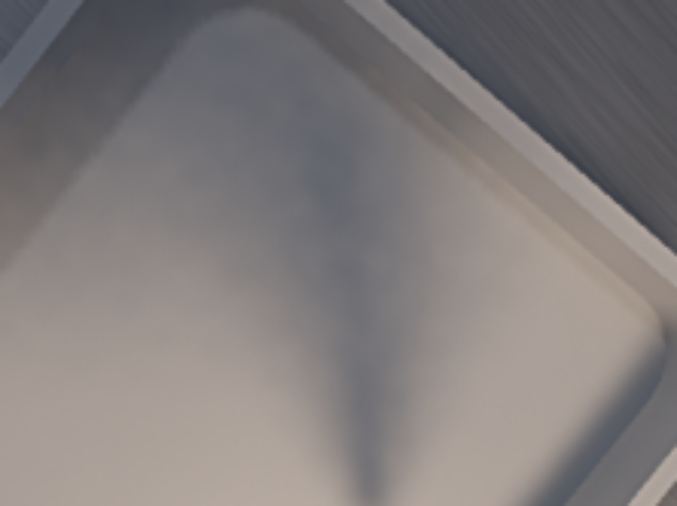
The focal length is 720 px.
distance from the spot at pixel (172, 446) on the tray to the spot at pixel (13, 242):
1.7 in
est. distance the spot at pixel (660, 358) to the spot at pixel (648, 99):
1.8 in
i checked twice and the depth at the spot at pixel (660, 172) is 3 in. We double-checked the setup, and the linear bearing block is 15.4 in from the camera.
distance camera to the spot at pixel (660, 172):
3 in
